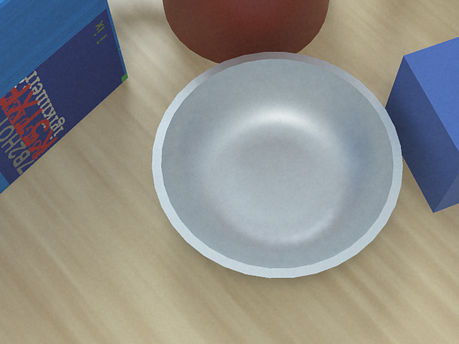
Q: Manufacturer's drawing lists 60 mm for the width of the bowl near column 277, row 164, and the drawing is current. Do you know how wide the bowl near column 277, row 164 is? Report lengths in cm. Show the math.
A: Actual span ≈ 6.0 cm (given)
There's nothing to calculate: the width is 6.0 cm.
